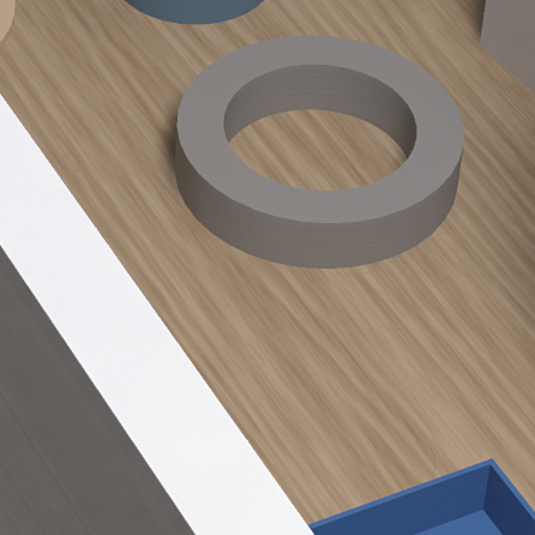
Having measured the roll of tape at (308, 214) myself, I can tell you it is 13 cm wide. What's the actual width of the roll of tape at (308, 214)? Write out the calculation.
Real size = 13.0 cm (as stated)
So the width is 13.0 cm.
